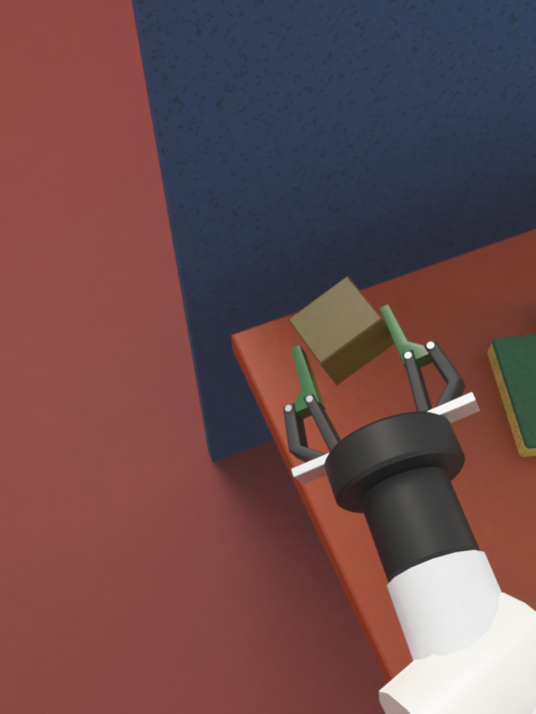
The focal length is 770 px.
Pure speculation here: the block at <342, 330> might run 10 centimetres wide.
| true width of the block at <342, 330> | 4.9 centimetres |
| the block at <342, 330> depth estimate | 49.6 centimetres |
